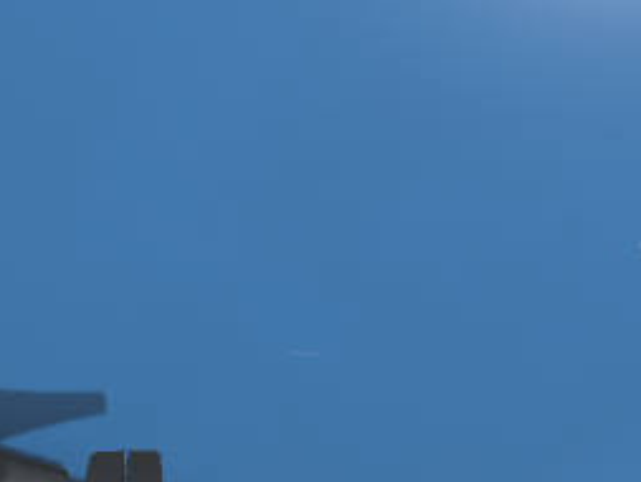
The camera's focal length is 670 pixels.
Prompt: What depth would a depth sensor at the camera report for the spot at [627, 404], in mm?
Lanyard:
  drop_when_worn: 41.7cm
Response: 167 mm

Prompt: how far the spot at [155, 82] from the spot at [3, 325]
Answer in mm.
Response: 59 mm

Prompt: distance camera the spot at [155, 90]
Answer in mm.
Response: 103 mm

